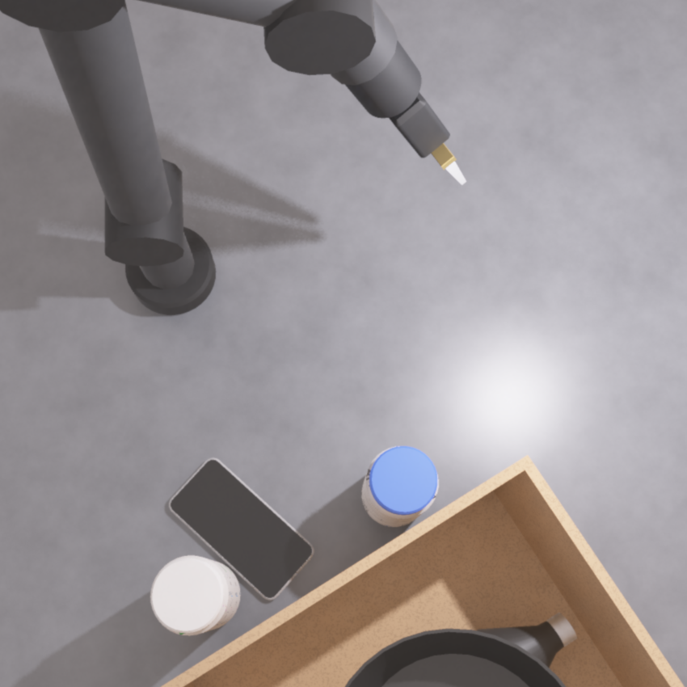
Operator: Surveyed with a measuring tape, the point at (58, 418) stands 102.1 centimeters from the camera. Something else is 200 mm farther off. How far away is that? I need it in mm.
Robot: 1221 mm
